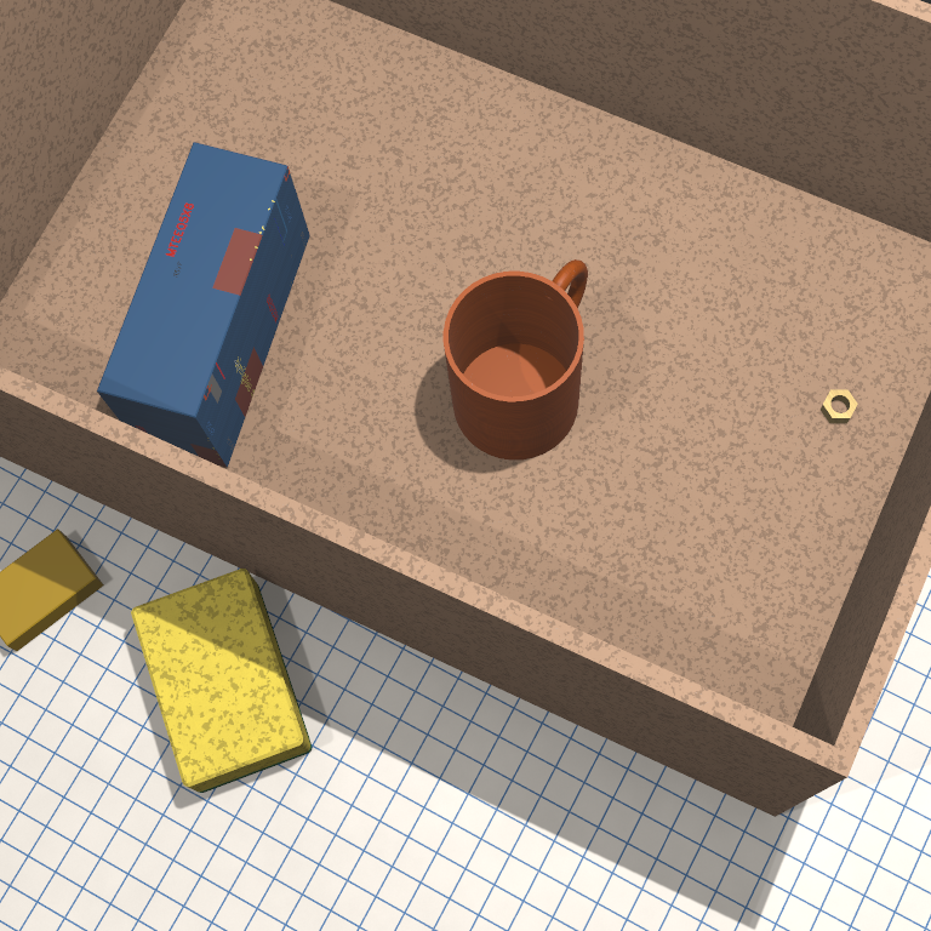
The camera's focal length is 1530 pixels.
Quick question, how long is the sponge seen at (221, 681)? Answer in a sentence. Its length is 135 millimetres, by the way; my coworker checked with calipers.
The true length of the sponge seen at (221, 681), not its pixel size, is 135 millimetres.
